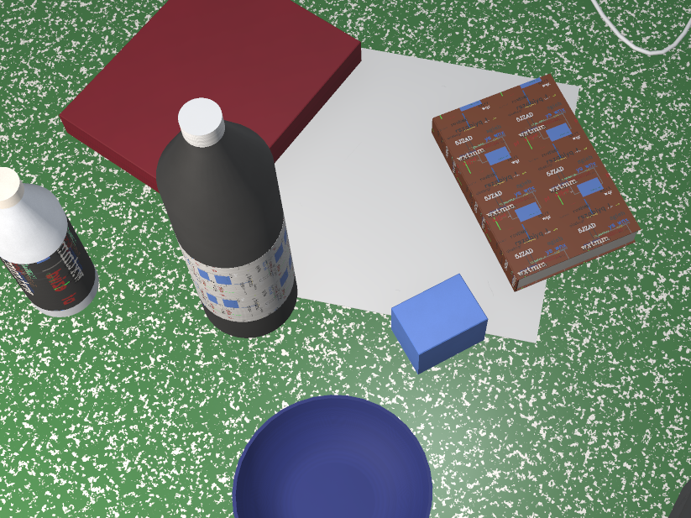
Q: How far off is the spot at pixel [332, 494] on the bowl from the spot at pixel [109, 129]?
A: 40.4 centimeters.
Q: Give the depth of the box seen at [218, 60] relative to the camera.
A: 117.9 centimeters.
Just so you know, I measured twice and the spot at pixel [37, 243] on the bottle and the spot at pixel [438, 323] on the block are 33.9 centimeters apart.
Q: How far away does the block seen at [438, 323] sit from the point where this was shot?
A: 103.7 centimeters.
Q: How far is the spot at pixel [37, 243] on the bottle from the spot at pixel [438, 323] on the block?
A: 33.9 centimeters.
